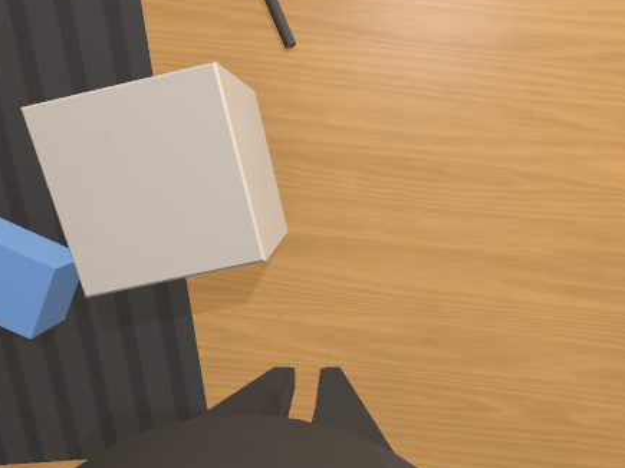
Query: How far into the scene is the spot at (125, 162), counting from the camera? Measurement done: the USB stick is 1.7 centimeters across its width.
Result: 13.8 centimeters.
